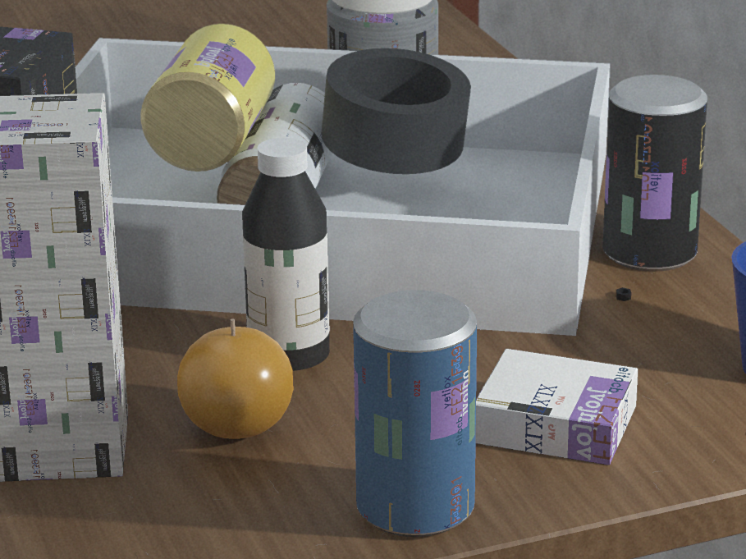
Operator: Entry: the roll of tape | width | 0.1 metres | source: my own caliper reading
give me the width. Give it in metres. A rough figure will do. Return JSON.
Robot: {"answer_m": 0.1}
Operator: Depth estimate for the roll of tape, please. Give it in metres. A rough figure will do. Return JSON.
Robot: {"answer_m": 1.4}
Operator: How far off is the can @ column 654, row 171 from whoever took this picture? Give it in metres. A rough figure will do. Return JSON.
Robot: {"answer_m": 1.4}
